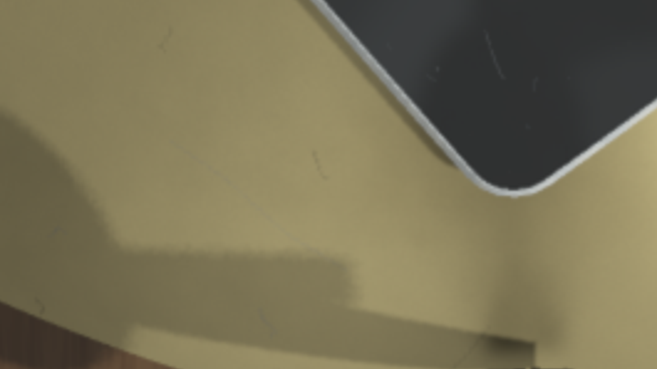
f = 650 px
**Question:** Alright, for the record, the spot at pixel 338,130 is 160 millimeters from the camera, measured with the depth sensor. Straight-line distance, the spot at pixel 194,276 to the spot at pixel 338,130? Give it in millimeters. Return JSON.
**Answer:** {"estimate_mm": 66}

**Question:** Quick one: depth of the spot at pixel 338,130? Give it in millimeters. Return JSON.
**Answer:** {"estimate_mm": 160}

